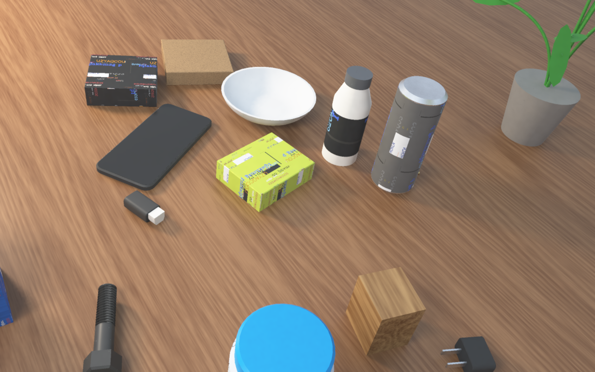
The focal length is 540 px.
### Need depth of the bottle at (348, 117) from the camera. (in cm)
61.3

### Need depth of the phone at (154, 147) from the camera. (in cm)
62.5

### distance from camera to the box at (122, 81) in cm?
67.8

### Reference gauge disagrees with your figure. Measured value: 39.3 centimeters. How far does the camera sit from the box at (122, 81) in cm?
39.3

